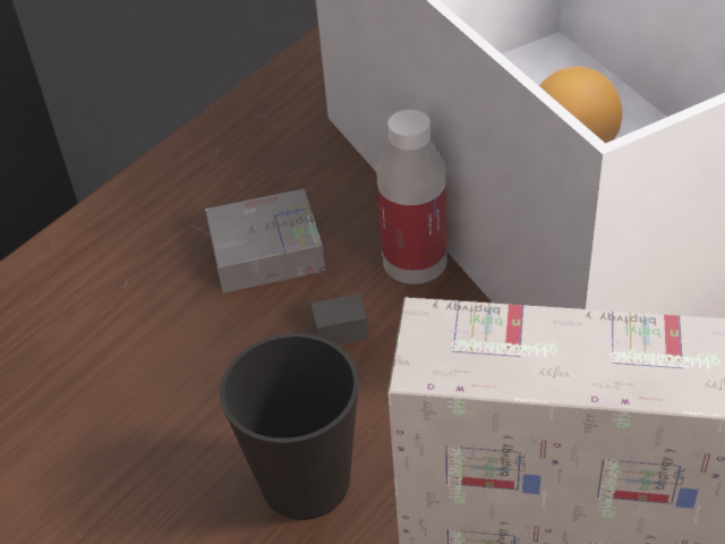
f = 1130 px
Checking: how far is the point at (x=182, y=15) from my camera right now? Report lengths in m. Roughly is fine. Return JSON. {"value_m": 2.88}
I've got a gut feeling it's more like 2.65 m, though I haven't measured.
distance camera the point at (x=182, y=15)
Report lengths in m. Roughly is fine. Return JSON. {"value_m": 2.88}
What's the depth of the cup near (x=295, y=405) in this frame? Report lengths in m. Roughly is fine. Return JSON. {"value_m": 0.75}
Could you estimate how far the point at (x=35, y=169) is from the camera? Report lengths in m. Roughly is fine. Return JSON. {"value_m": 2.09}
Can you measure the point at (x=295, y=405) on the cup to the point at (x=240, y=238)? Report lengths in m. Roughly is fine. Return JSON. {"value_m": 0.19}
